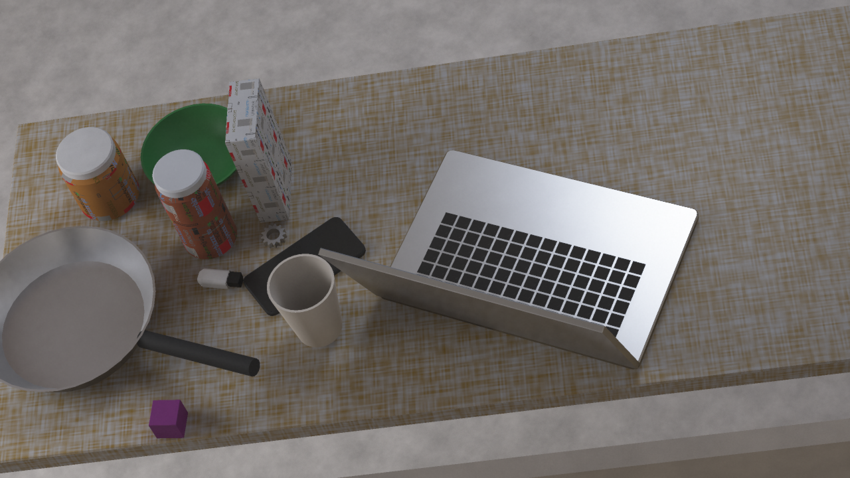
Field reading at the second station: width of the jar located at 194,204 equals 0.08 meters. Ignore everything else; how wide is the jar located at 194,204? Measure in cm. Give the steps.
True span = 8.0 cm, as given
Answer: 8.0 cm
